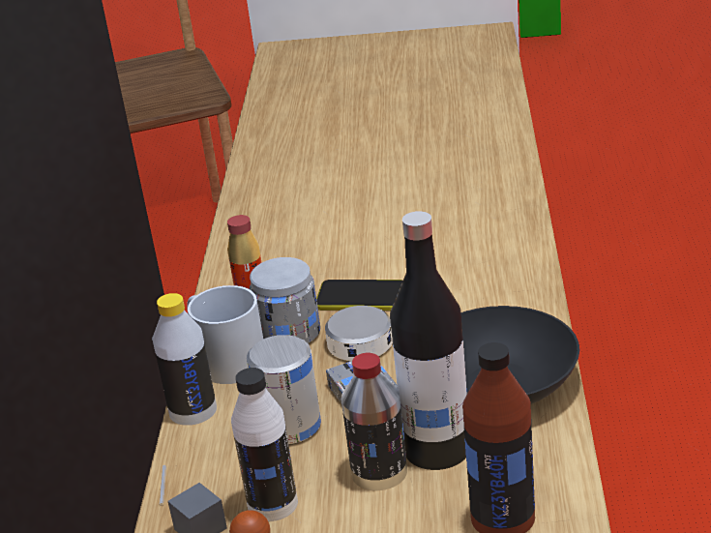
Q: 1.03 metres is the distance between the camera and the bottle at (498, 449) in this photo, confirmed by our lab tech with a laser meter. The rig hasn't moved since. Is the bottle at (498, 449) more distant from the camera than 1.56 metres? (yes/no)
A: No.
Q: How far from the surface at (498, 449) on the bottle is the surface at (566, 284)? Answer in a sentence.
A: Measured in 3D, the distance from the surface at (498, 449) on the bottle to the surface at (566, 284) is 1.54 metres.
